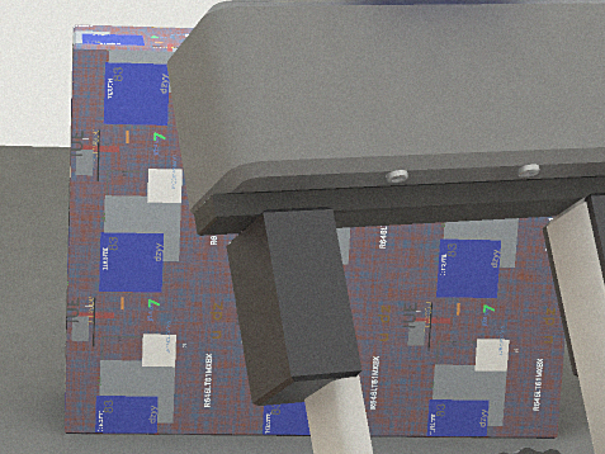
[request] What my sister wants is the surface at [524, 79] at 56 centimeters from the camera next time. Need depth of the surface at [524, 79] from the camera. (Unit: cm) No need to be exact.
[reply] Approximately 47 centimeters
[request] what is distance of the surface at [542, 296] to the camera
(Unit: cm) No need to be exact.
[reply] Approximately 328 centimeters
